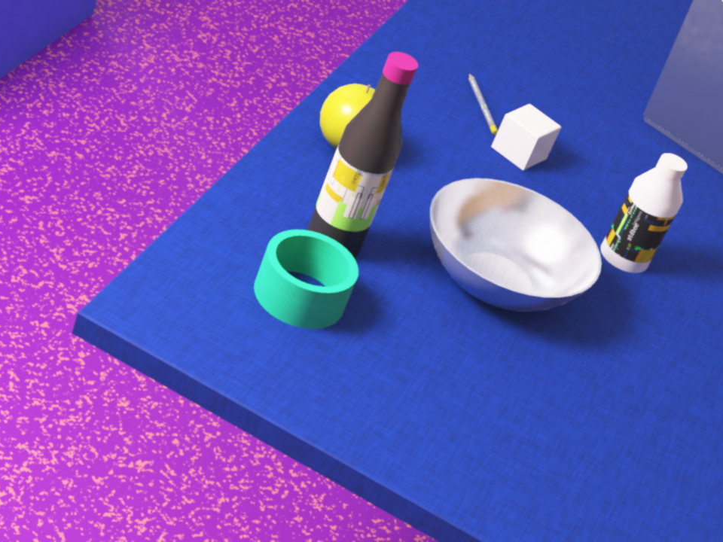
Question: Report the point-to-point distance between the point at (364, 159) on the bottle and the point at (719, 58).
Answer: A straight line from the point at (364, 159) on the bottle to the point at (719, 58) would be 0.59 metres long.

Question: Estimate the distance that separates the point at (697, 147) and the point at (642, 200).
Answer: The Euclidean distance from the point at (697, 147) to the point at (642, 200) measures 0.32 metres.

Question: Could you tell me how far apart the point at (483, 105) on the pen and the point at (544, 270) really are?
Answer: The point at (483, 105) on the pen and the point at (544, 270) are 0.31 metres apart.

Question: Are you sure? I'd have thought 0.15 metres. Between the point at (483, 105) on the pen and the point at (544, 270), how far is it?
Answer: A string stretched from the point at (483, 105) on the pen to the point at (544, 270) would measure 0.31 metres.

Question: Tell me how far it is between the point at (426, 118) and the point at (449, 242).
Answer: The vector from the point at (426, 118) to the point at (449, 242) has a length of 0.25 metres.

